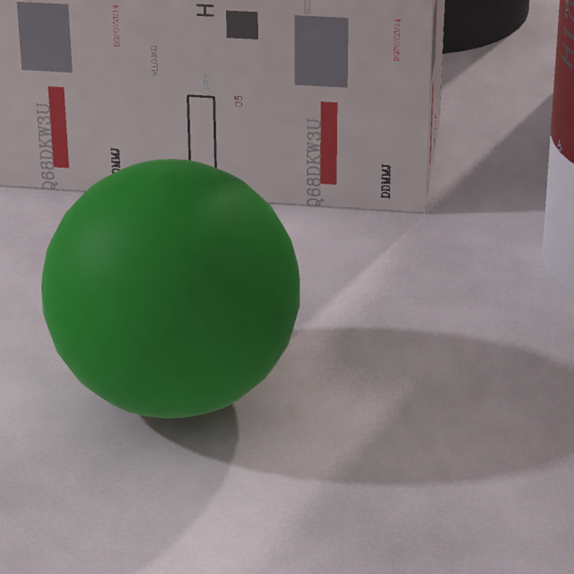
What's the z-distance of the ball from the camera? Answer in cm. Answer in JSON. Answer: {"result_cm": 53.9}
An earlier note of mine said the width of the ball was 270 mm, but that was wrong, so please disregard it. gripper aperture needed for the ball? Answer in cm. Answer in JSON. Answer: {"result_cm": 6.5}
